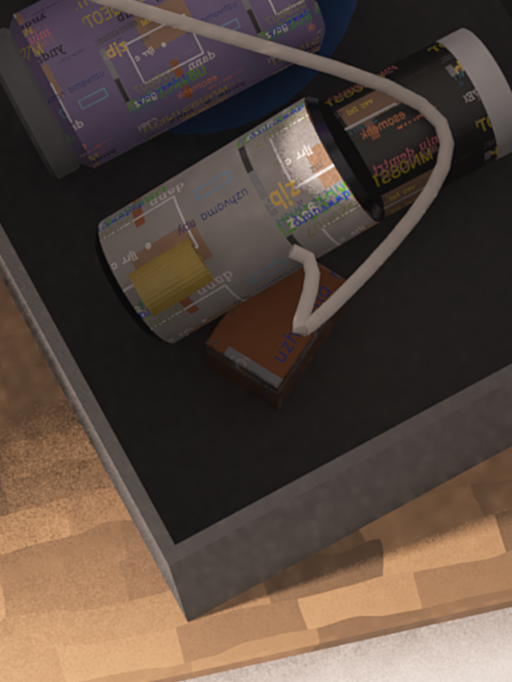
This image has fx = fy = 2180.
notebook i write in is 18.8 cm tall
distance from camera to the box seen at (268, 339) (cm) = 103.3
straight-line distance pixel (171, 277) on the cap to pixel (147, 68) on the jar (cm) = 11
